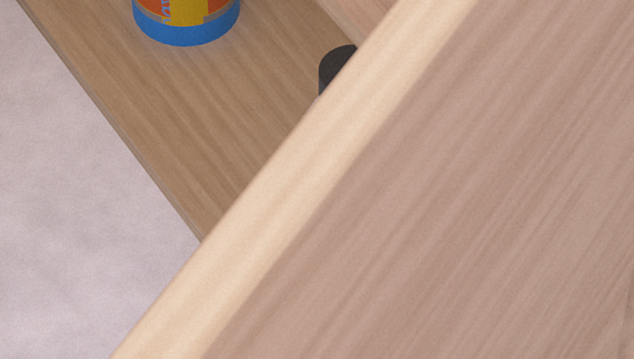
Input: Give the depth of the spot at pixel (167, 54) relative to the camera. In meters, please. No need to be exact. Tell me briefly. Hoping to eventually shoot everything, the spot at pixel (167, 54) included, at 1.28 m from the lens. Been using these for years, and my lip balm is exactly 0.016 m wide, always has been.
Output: 1.15 m, roughly.
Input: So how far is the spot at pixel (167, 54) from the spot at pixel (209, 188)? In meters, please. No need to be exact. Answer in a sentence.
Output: It's about 0.09 m.
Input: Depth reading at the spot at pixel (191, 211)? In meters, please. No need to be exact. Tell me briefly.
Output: About 1.08 m.
